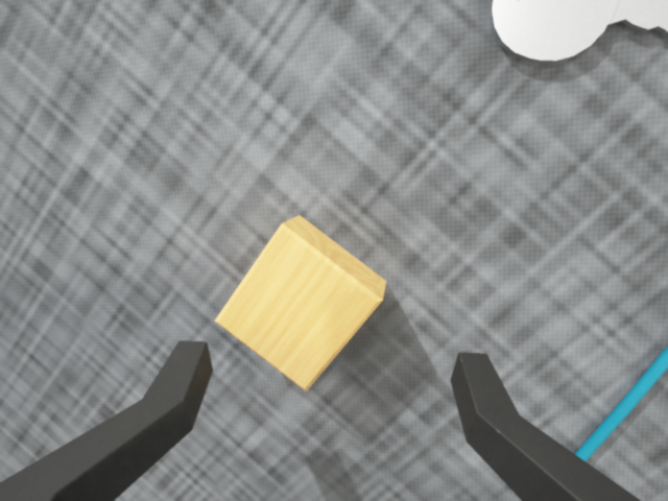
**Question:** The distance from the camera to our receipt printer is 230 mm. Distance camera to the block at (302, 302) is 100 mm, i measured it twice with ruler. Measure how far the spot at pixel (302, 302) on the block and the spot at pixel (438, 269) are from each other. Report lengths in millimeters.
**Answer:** I get 39 mm.

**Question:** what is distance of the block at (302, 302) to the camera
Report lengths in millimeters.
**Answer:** The depth is 100 mm.

